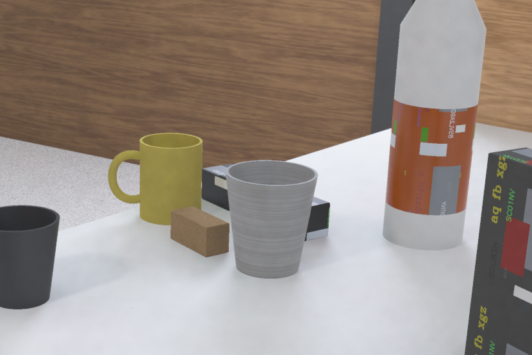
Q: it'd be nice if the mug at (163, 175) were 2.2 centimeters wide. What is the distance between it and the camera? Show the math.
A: True span ≈ 10.6 cm
Edges: (108, 177), (201, 179)
Span in pixels = √((201 − 108)² + (179 − 177)²) = 93 px
Focal length ≈ 1010 px
Depth = focal length × true span ÷ span in pixels = 1010 × 10.6 ÷ 93 = 115.1 cm
